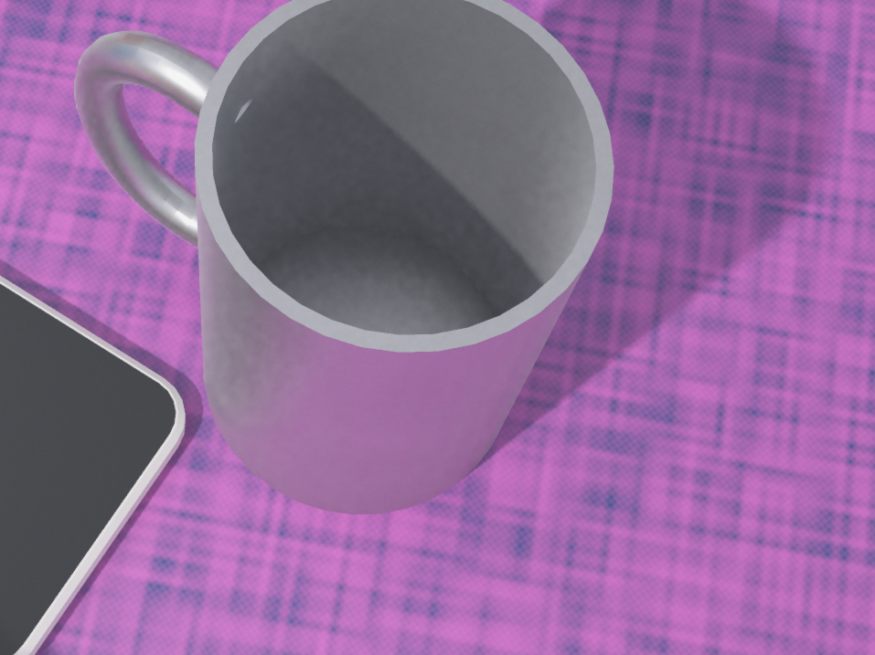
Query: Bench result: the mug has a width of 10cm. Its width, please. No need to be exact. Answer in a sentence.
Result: For the mug, the width is 10cm.
